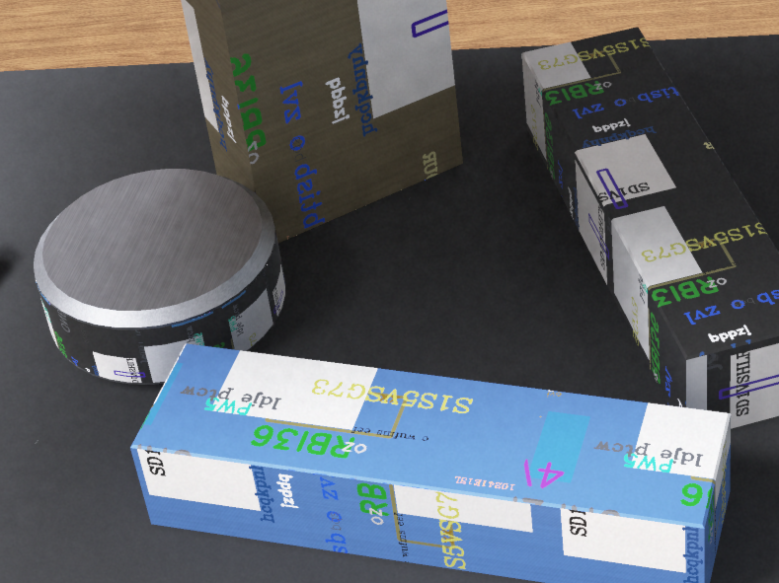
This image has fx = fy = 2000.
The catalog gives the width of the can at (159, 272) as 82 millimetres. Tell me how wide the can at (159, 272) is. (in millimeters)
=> 82 millimetres
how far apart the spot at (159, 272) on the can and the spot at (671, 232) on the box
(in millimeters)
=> 176 millimetres
